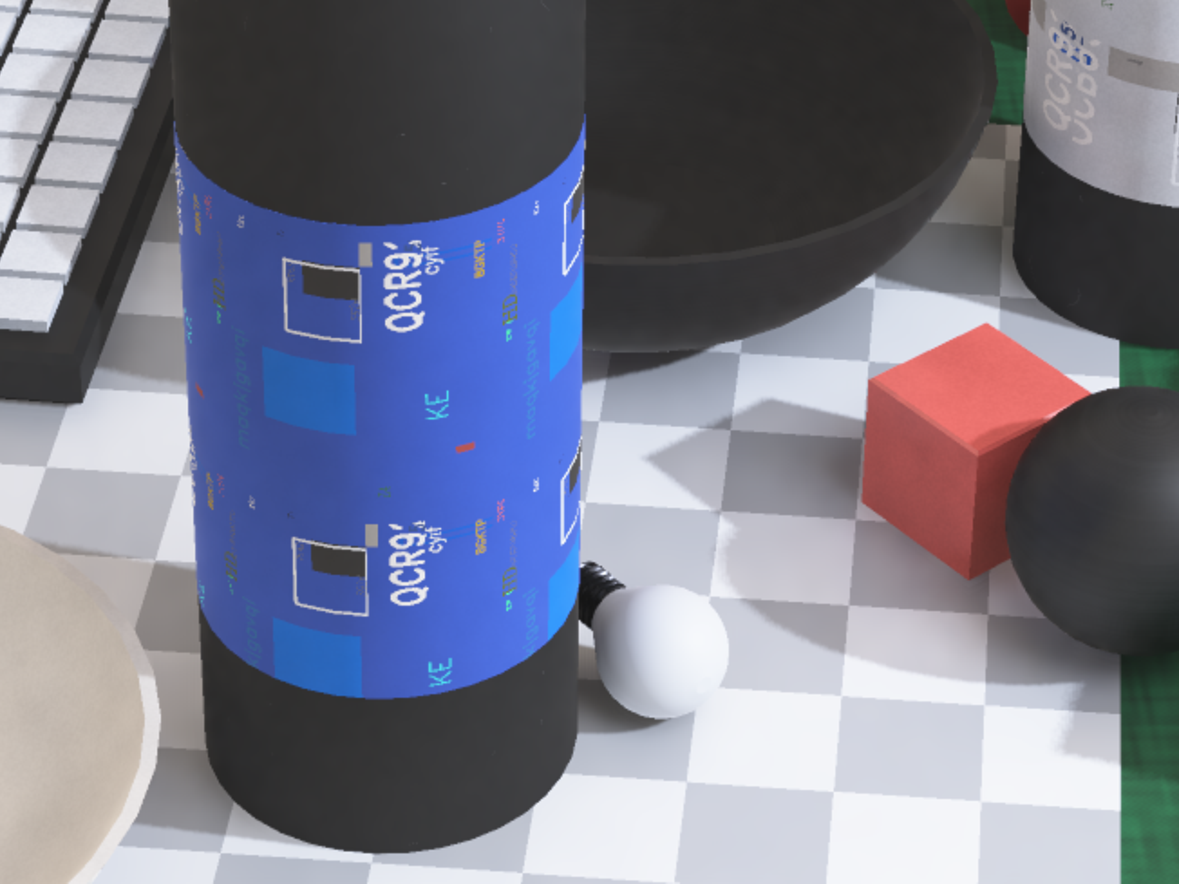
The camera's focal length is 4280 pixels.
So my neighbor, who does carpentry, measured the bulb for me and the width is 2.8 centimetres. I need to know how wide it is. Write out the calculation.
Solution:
Physical span ≈ 2.8 cm (from the question)
So the width is 2.8 cm.
